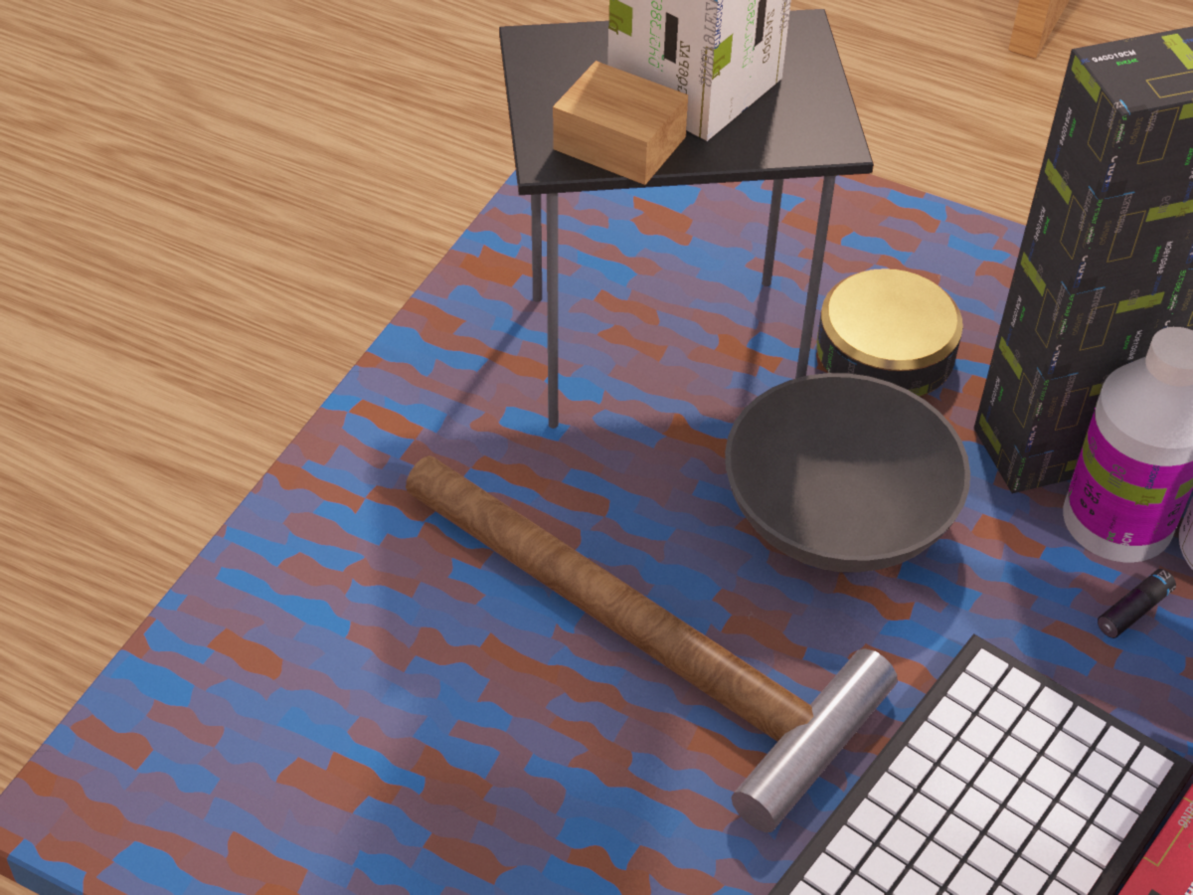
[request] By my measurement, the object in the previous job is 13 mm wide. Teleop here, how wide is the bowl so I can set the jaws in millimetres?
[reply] 133
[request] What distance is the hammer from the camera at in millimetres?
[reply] 957
